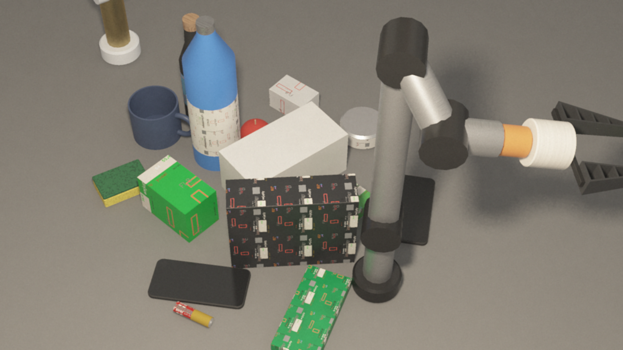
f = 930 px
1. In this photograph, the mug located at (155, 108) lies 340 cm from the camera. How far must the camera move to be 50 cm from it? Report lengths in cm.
290
